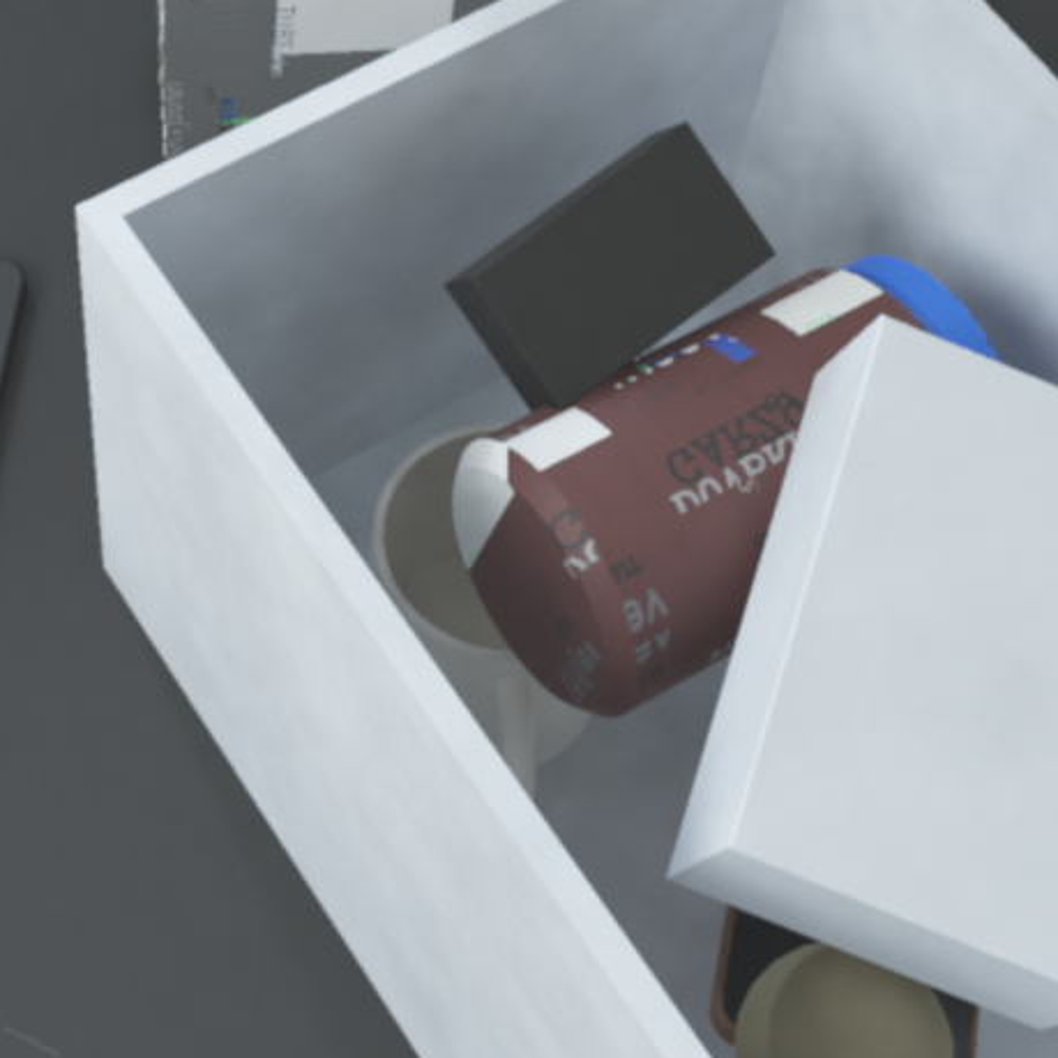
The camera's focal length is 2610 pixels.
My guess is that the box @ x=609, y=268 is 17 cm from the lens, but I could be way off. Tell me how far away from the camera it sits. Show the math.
Physical span ~ 8.2 cm
Opposite edges: (494, 354), (728, 185)
Apparent span = sqrt((728 - 494)**2 + (354 - 185)**2) = 289 px
Depth = focal length * physical span / apparent span = 2610 * 8.2 / 289 = 74.1 cm
